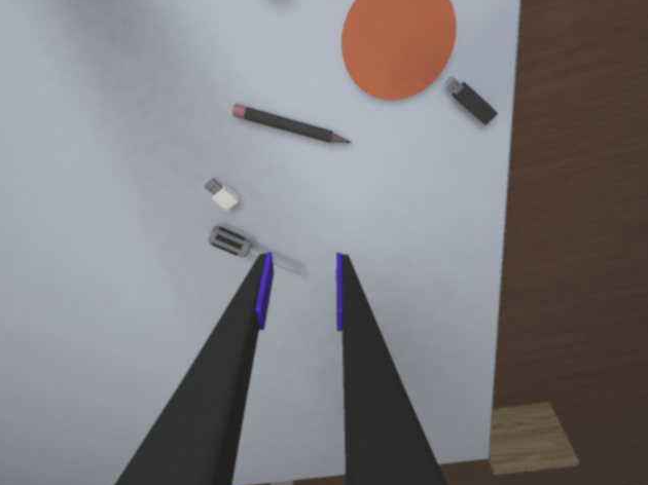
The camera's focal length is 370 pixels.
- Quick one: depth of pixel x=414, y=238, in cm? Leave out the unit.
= 40.3
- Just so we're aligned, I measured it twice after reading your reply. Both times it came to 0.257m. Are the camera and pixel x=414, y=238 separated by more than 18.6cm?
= Yes
